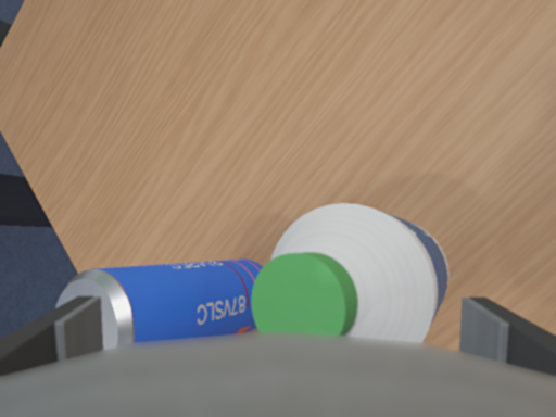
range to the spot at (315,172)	0.261 meters
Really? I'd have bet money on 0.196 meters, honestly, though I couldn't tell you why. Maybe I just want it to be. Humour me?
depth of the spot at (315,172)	0.261 meters
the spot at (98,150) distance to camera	0.377 meters
